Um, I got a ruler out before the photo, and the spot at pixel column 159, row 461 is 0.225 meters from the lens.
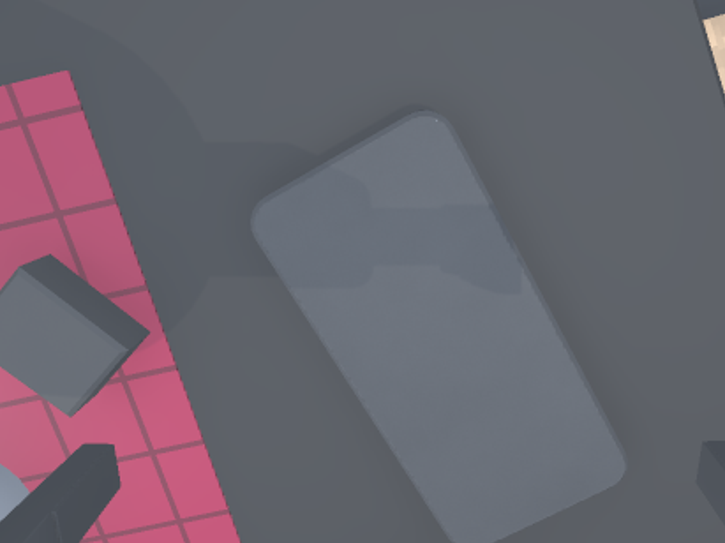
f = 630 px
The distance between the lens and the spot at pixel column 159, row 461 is 0.225 meters.
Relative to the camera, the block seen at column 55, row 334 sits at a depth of 0.195 meters.
